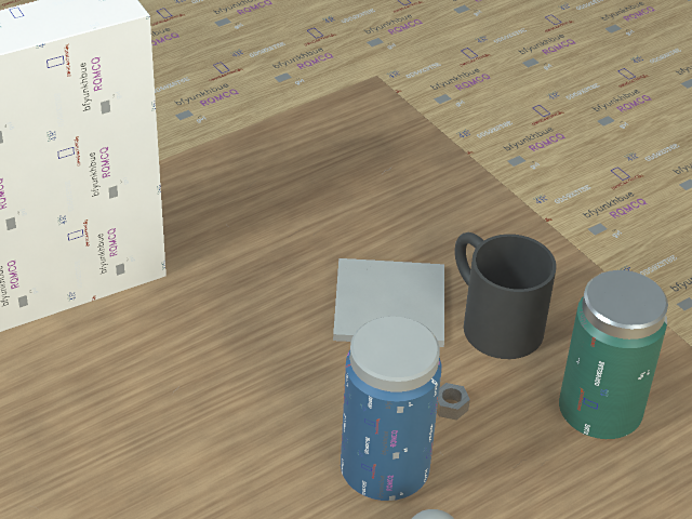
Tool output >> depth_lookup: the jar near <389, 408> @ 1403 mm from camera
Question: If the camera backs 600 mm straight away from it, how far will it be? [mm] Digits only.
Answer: 2003

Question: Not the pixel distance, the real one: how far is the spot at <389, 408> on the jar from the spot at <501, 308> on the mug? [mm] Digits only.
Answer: 252

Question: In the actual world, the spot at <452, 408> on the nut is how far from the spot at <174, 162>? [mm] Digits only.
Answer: 523

